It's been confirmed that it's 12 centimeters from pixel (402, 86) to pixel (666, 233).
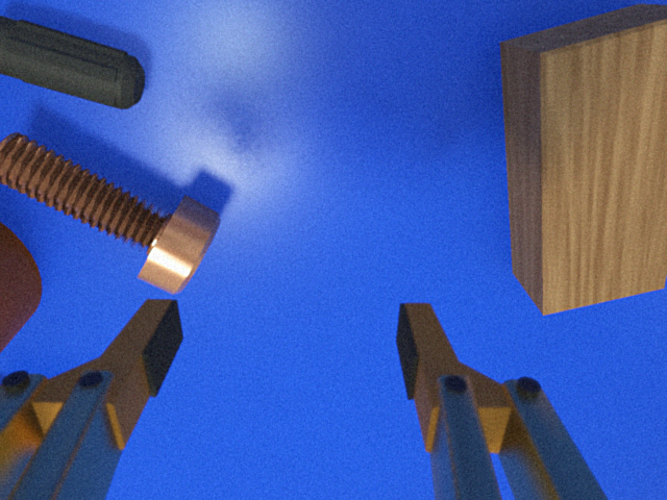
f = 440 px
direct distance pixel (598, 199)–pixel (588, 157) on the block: 1.9 centimeters
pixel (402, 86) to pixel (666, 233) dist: 12 centimeters
